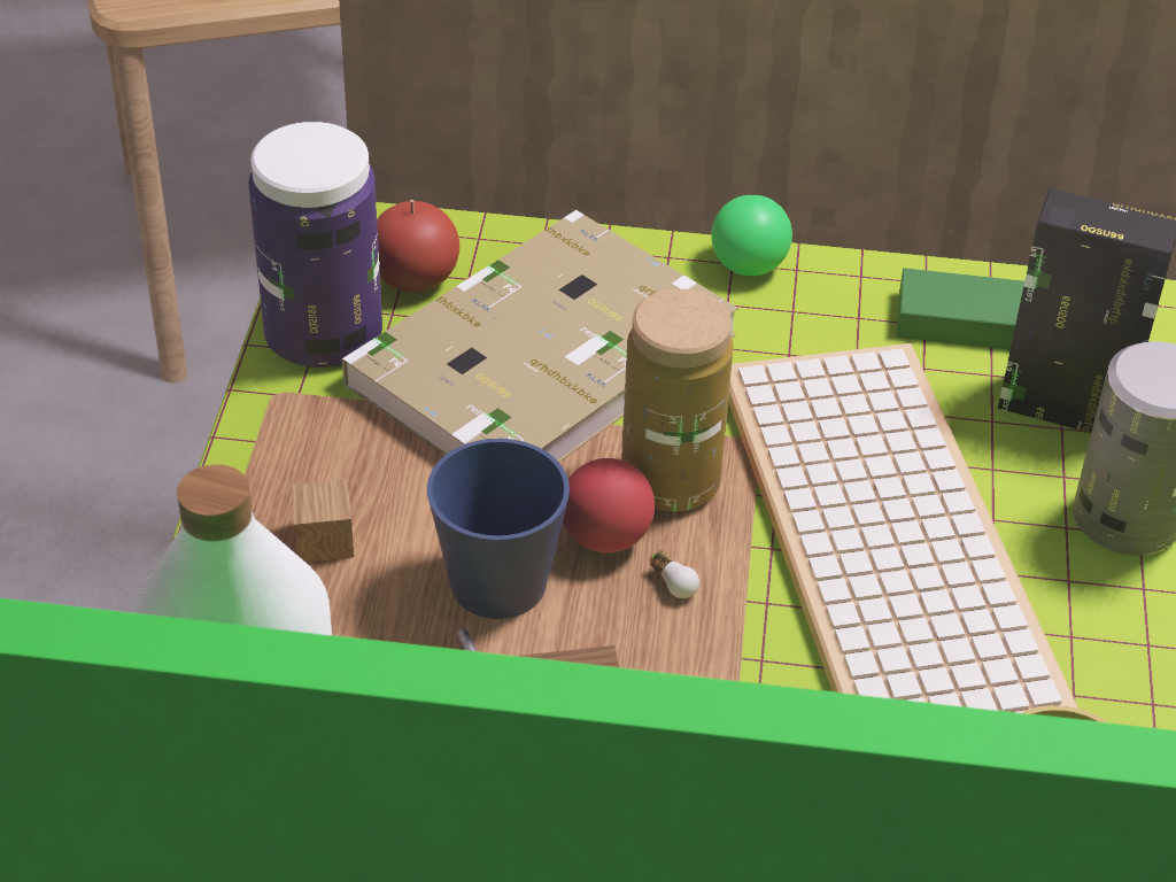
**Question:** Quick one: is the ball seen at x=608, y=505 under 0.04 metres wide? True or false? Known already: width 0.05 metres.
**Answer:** false

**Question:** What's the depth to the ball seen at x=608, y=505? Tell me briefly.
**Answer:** The camera is 1.25 metres from the ball seen at x=608, y=505.

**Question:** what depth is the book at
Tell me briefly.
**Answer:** It's 1.39 metres away.

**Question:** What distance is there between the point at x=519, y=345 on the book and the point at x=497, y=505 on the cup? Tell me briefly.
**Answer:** Straight line: 0.15 metres.

